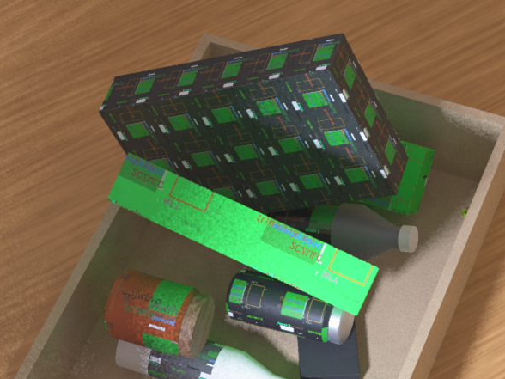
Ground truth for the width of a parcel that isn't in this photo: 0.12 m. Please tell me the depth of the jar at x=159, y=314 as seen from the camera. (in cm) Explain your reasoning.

True span ≈ 7.9 cm
Edges: (149, 348), (169, 280)
Span in pixels = √((169 − 149)² + (348 − 280)²) = 71 px
Focal length ≈ 1850 px
Distance = focal length × true span / span in pixels = 1850 × 7.9 / 71 = 205.8 cm
